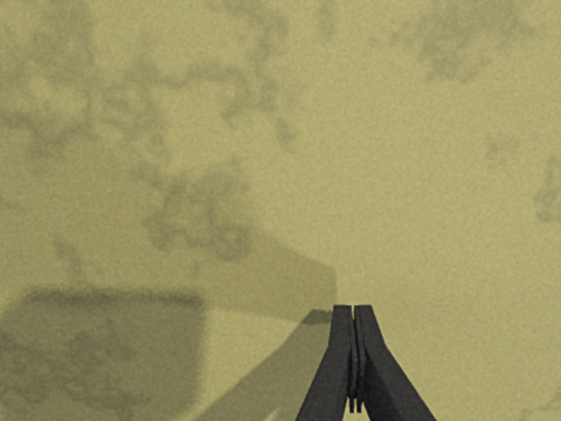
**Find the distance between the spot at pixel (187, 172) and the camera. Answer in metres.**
approx. 0.112 m

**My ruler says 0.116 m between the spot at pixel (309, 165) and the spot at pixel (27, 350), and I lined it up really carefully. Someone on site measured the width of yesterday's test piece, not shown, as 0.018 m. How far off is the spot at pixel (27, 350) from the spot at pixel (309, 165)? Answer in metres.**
0.116 m

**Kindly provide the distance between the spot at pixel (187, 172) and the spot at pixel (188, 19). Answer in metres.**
approx. 0.041 m

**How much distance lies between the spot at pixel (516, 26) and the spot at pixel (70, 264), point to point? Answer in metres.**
approx. 0.152 m

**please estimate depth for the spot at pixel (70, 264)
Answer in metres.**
approx. 0.123 m

